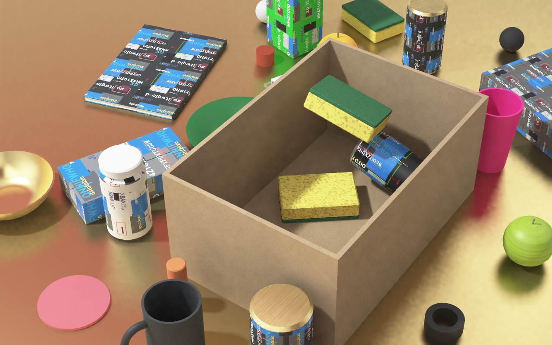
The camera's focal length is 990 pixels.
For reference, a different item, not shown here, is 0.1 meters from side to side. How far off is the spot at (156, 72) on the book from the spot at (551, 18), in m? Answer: Roughly 0.73 meters.
